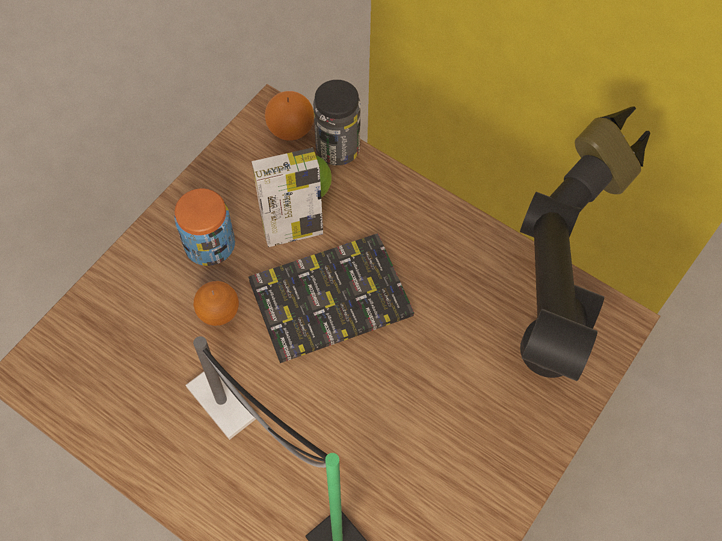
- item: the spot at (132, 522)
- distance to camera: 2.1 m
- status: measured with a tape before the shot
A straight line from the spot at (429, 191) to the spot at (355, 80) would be 1.28 m long.
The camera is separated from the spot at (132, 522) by 2.1 m.
